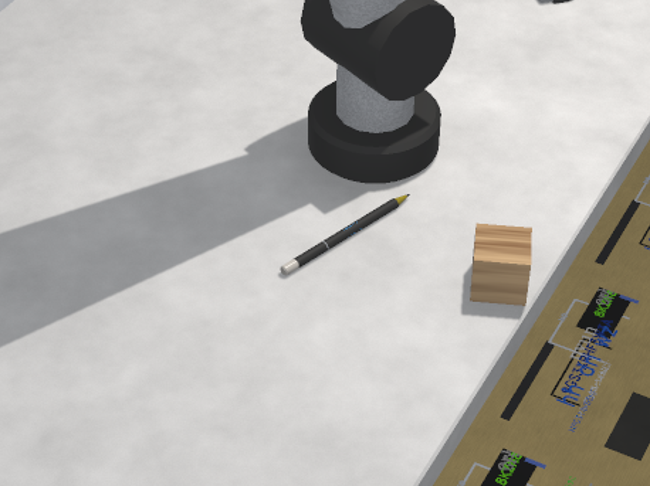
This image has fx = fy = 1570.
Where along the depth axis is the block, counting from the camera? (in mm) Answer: It's 1057 millimeters away.
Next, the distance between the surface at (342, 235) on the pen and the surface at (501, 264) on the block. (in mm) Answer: Roughly 126 millimeters in a straight line.
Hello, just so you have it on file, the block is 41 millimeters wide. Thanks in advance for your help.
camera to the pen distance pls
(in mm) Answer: 1217 millimeters from the camera.
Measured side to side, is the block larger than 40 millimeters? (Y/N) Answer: Y
